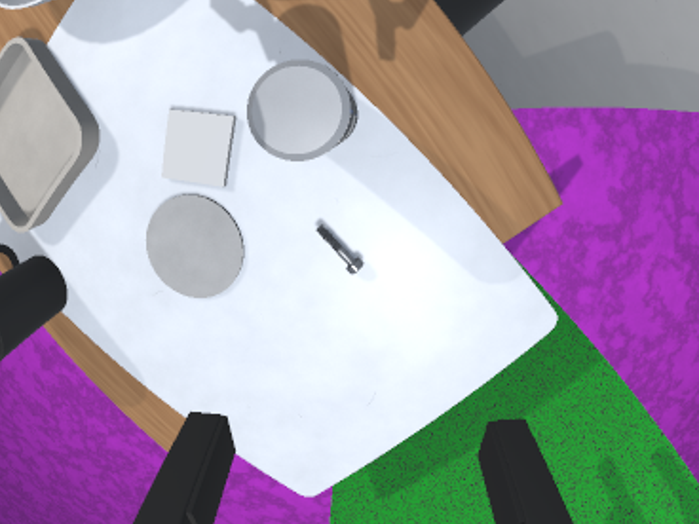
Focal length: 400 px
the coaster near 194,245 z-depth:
354 millimeters
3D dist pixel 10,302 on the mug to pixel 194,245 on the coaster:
202 millimeters
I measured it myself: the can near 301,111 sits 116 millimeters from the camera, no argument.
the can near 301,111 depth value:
116 millimeters
